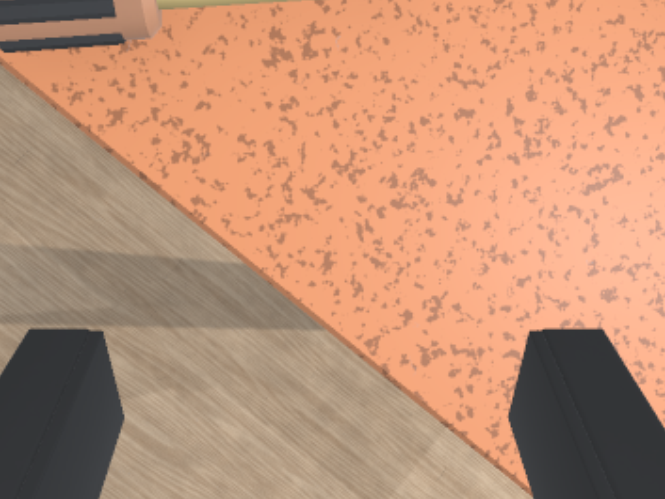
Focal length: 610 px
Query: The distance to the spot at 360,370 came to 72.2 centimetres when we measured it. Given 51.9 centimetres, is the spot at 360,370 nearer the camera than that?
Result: no
